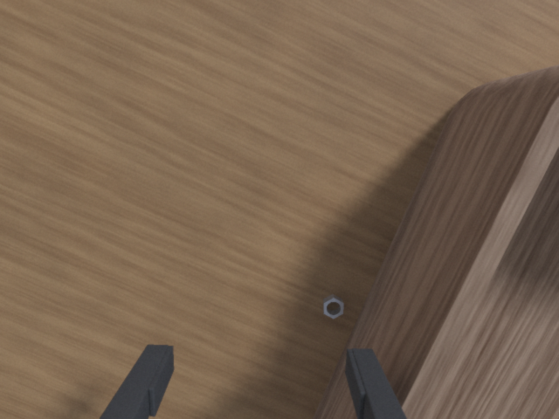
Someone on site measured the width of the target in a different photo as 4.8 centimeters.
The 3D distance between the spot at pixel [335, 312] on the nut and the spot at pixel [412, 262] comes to 5 centimeters.
